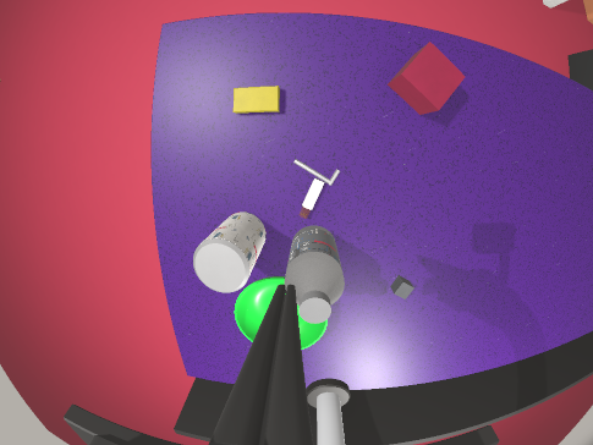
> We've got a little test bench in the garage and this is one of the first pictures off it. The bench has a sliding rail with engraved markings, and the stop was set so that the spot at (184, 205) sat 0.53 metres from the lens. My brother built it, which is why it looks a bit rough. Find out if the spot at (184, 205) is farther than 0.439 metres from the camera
Yep
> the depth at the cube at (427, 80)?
0.358 metres
